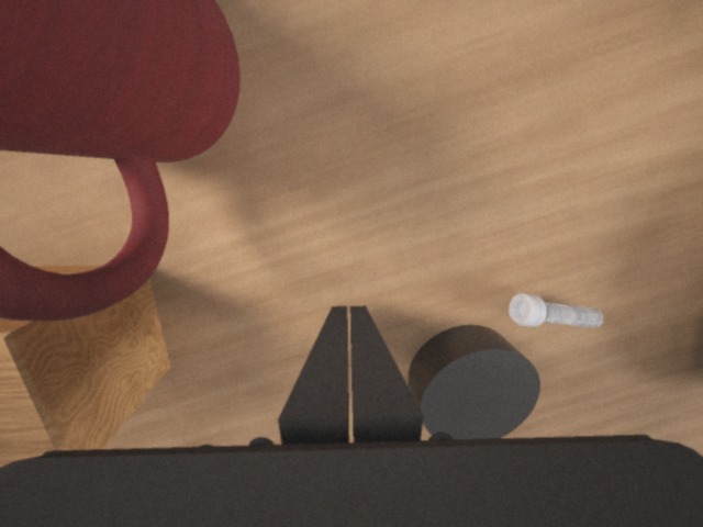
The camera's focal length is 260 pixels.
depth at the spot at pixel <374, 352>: 78 millimeters.
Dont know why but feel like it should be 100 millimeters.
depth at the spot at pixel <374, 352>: 78 millimeters.
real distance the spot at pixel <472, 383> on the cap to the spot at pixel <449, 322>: 30 millimeters.
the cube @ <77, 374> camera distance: 81 millimeters.
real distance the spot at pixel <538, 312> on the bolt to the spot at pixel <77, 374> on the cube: 177 millimeters.
